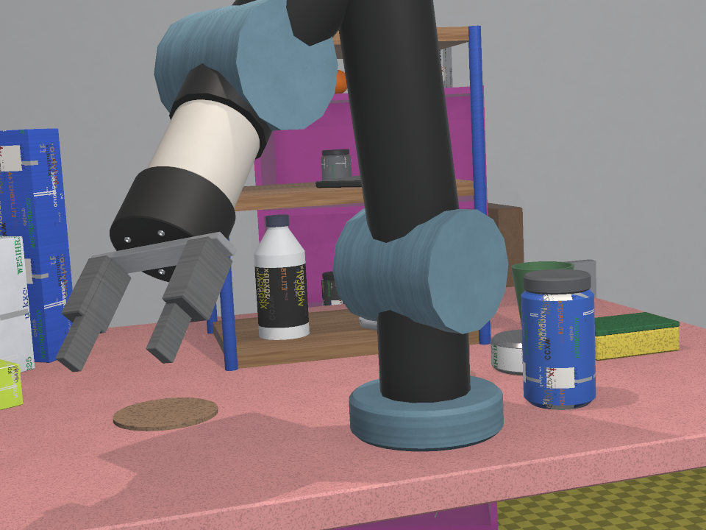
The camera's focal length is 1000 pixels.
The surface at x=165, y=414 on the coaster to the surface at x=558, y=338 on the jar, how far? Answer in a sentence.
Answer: In the real scene, the surface at x=165, y=414 on the coaster and the surface at x=558, y=338 on the jar are separated by 15.2 inches, point to point.
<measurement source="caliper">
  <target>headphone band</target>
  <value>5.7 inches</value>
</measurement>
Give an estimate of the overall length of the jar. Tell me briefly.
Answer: The longest visible dimension of the jar is 5.2 inches.
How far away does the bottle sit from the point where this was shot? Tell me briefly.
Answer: Measured from the camera, the bottle is 48.4 inches away.
